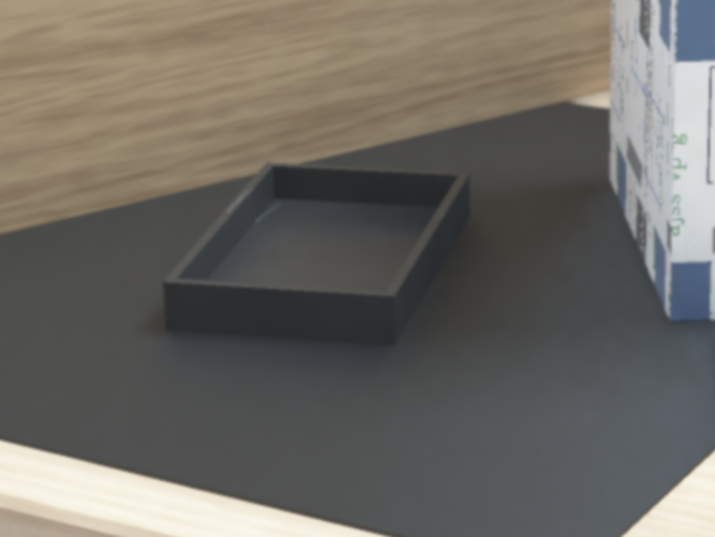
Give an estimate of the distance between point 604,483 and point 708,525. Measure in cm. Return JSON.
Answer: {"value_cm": 2.6}
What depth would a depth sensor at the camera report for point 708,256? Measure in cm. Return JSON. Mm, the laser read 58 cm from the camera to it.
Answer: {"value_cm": 58}
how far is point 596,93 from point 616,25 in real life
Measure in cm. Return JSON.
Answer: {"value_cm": 11.1}
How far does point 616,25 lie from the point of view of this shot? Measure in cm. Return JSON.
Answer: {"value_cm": 66.1}
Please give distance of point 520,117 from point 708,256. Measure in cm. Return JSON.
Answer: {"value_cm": 17.4}
